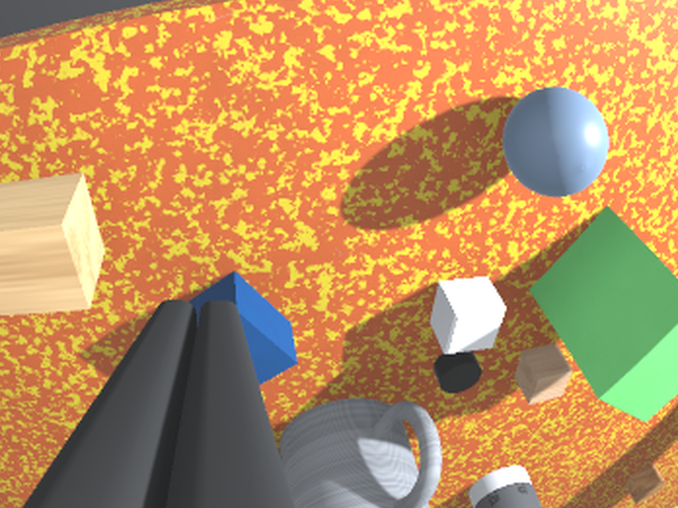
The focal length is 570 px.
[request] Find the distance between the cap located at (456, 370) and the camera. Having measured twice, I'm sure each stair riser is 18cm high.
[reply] That's 29cm.
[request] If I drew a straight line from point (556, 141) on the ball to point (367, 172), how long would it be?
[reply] Just about 7.6cm.
